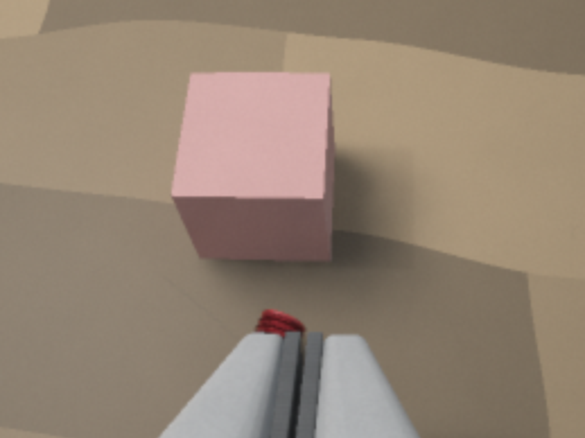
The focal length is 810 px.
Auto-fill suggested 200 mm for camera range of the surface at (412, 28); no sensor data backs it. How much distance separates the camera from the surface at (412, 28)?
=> Estimated at 206 mm.
